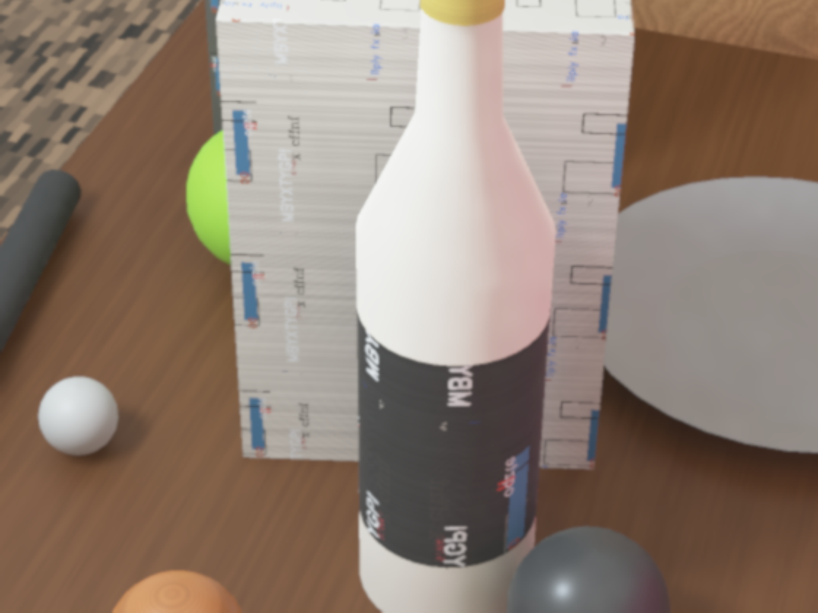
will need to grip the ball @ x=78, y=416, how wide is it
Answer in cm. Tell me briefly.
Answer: About 3.5 cm across.
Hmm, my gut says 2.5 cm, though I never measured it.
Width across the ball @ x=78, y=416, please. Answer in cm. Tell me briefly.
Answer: Just about 3.5 cm.
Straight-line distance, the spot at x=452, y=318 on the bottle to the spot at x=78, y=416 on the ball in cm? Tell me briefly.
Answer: Around 24.1 cm, point to point.
